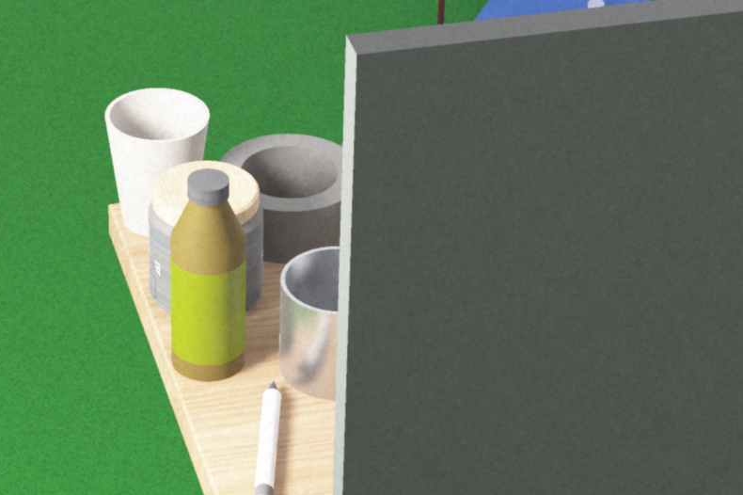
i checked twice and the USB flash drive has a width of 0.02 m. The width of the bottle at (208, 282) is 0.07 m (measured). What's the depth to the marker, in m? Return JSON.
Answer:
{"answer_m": 2.81}
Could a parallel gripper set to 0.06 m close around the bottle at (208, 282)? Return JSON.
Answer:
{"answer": false}
